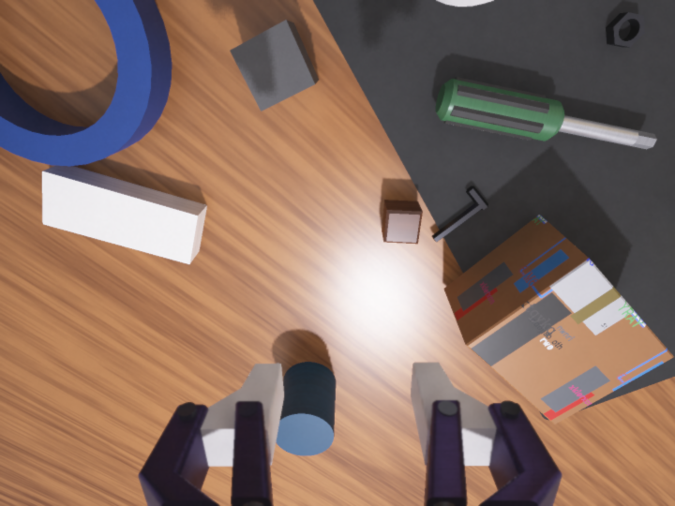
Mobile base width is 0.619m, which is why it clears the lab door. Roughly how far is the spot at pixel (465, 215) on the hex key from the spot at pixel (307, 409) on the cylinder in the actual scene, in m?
~0.149m
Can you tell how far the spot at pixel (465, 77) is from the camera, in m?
~0.203m
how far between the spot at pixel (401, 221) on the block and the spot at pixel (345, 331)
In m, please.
~0.094m
